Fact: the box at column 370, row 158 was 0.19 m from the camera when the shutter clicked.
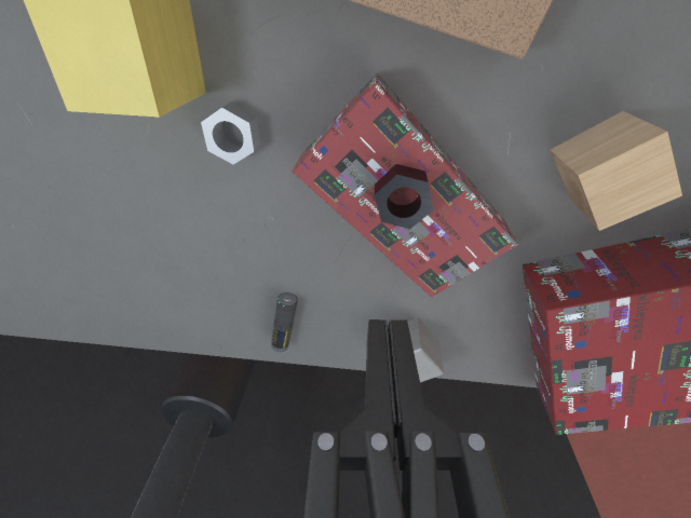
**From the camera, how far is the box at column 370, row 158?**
It's 0.19 m away.

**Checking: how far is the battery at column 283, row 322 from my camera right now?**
0.29 m.

